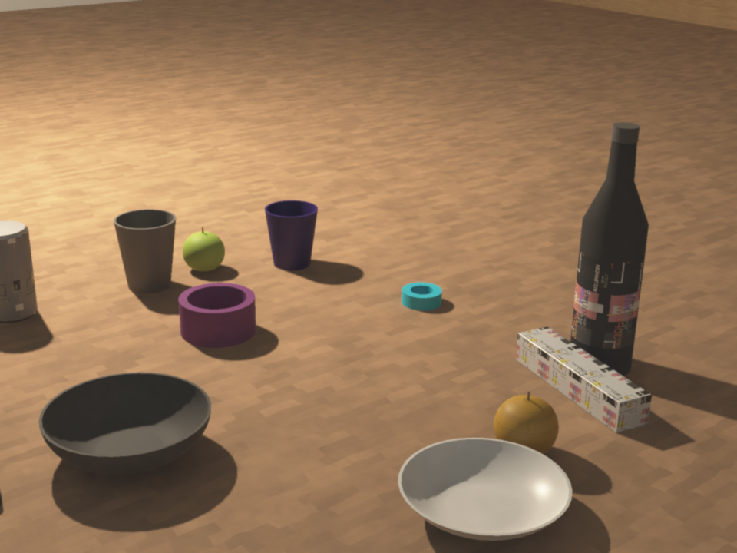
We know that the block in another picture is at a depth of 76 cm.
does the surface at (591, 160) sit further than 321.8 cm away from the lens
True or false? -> False.
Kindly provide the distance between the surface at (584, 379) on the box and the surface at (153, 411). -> Approx. 48 cm.
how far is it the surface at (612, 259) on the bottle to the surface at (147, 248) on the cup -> Approx. 63.1 cm.
